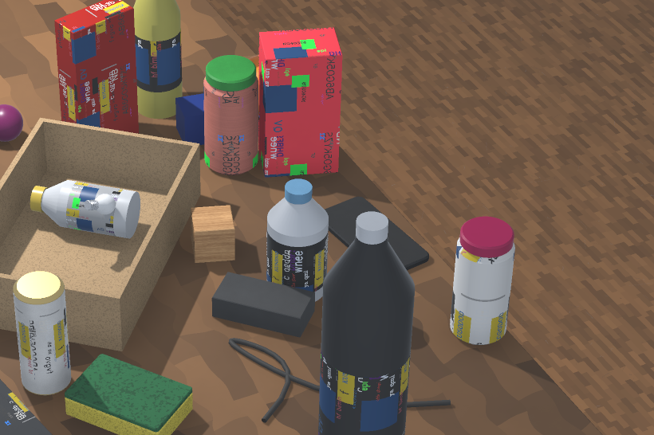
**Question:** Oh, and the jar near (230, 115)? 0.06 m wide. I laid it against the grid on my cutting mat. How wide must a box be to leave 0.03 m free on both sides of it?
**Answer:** 0.12 m.

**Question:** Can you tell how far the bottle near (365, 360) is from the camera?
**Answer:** Approximately 1.8 m.

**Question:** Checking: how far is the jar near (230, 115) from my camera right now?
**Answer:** Approximately 2.24 m.

